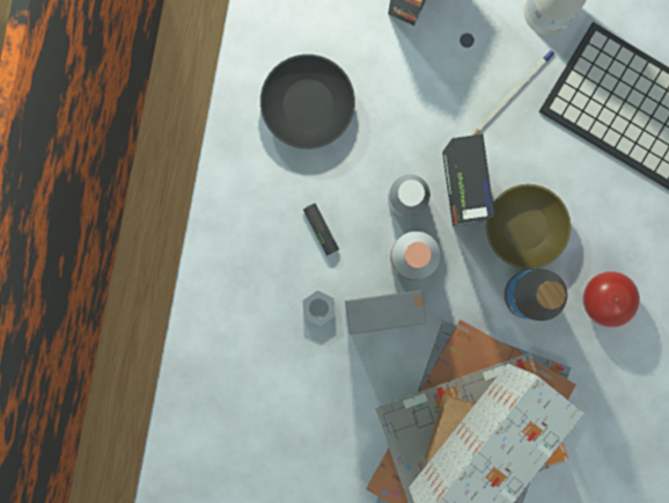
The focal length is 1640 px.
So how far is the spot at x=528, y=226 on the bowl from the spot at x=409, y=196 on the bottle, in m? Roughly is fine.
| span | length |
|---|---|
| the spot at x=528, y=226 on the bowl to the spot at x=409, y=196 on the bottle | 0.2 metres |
No need to estimate: it's 0.2 metres.

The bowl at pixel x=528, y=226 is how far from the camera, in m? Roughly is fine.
It's 2.1 metres away.

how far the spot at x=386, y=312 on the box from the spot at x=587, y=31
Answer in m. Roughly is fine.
Straight line: 0.5 metres.

